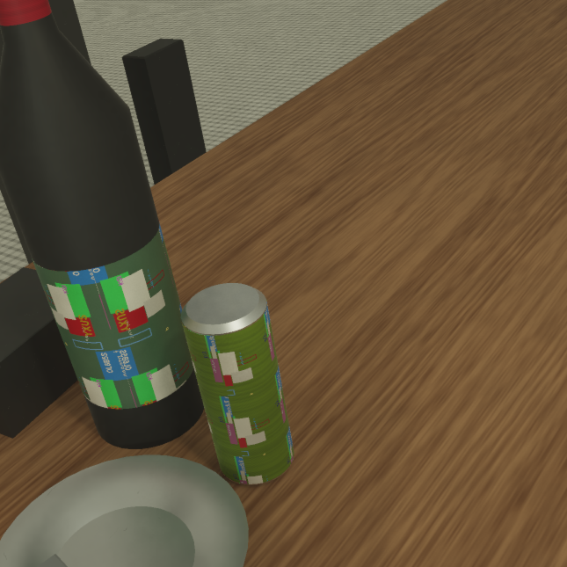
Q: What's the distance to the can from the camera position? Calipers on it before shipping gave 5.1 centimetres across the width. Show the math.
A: Actual size = 5.1 cm (given)
Opposite edges: (200, 391), (280, 376)
Apparent size = √((280 - 200)² + (391 - 376)²) = 81 px
Focal length ≈ 770 px
Depth = focal length × actual size / apparent size = 770 × 5.1 / 81 = 48.5 cm
